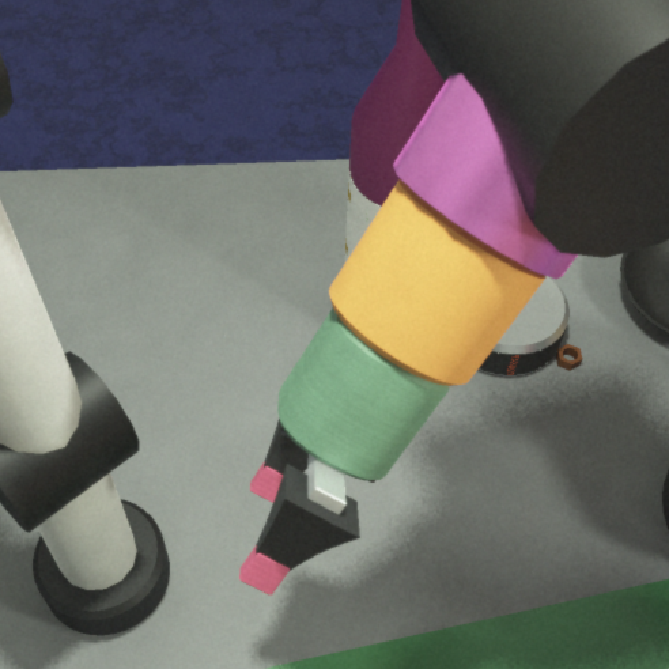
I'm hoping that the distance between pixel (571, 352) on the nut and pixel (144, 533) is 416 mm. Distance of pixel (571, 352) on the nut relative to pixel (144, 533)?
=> Approximately 335 mm
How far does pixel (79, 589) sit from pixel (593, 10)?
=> Approximately 426 mm
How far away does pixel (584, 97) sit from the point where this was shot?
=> Approximately 277 mm
